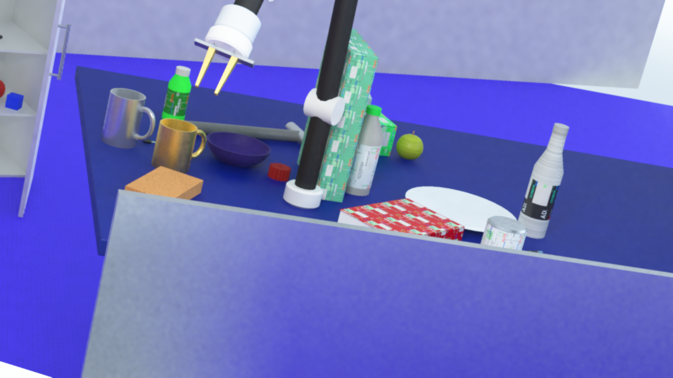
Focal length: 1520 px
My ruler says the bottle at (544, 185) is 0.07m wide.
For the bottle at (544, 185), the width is 0.07m.
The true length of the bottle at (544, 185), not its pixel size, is 0.28m.
